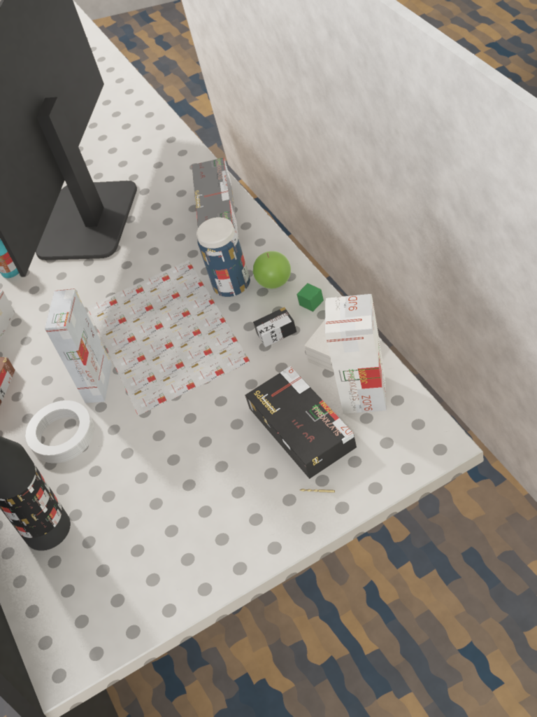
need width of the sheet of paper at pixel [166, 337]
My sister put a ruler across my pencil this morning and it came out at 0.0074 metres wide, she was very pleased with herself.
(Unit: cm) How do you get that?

Depth ≈ 178.4 cm
Opposite edges: (112, 361), (219, 310)
Span in pixels = √((219 − 112)² + (361 − 310)²) = 119 px
Focal length ≈ 1000 px
Physical span = depth × span in pixels ÷ focal length = 178.4 × 119 ÷ 1000 = 21.2 cm
